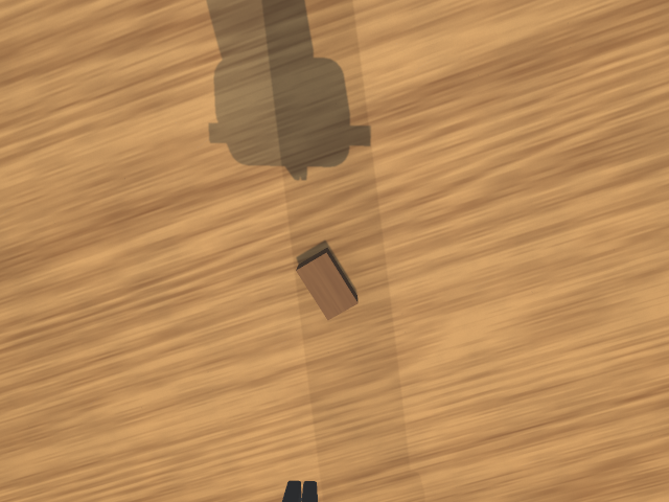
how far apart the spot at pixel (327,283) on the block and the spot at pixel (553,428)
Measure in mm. 239 millimetres
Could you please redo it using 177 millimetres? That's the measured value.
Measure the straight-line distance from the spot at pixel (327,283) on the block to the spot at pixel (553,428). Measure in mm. 177 millimetres
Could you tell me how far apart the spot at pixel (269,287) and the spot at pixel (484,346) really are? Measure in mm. 138 millimetres
